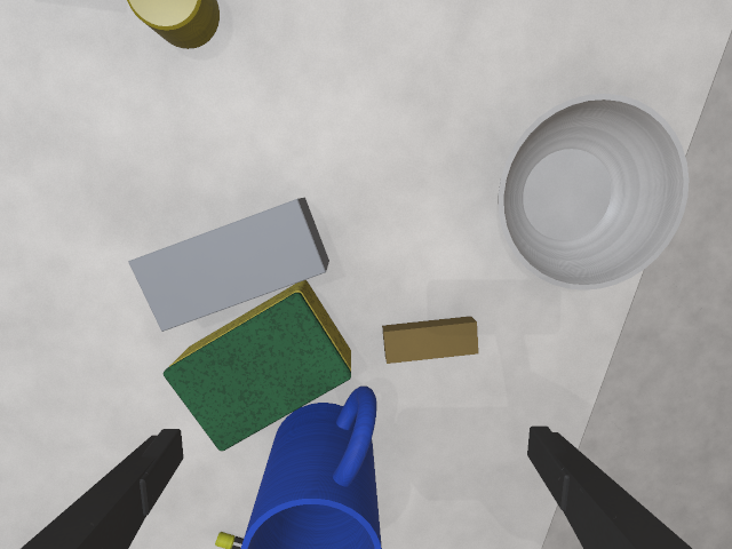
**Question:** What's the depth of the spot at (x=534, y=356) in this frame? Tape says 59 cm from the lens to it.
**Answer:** 59 cm

